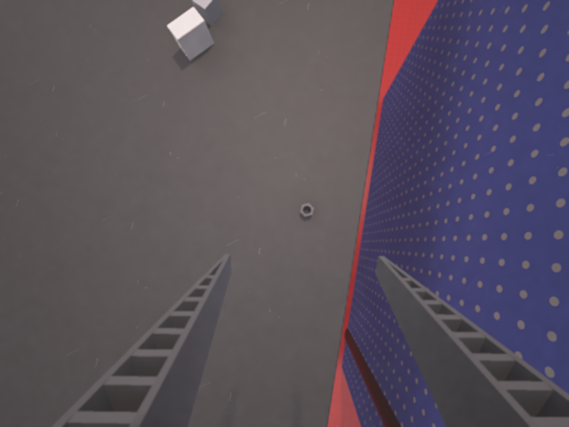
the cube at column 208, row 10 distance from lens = 40.9 cm
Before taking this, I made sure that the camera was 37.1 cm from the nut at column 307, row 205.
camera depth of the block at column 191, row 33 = 38.8 cm
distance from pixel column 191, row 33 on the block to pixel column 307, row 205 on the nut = 33.5 cm
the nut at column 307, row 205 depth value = 37.1 cm
